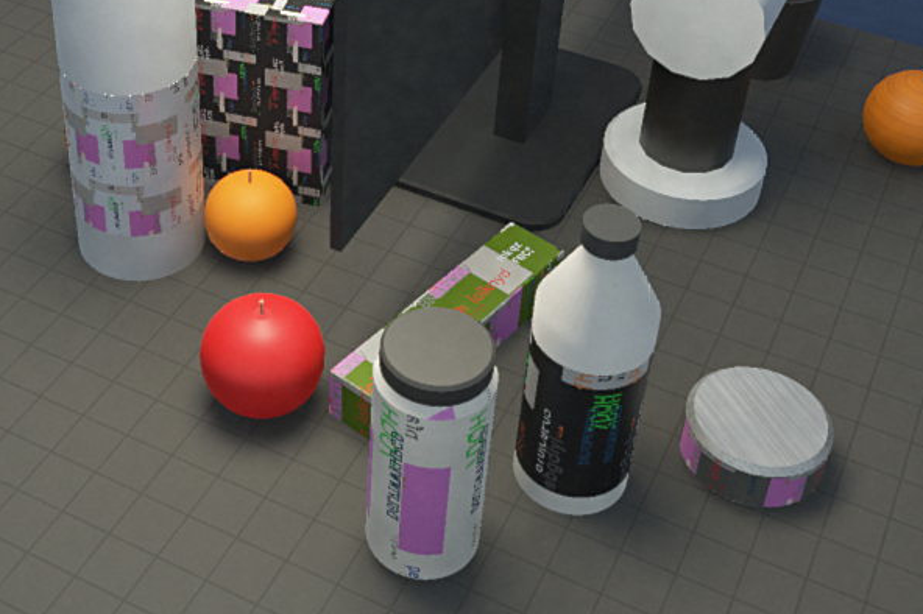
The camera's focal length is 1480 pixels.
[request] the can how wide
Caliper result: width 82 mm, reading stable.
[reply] 82 mm
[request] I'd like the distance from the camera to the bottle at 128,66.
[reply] Approx. 893 mm
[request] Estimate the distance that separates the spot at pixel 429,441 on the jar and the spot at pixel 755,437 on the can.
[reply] Approx. 227 mm
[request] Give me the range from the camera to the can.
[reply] Approx. 852 mm
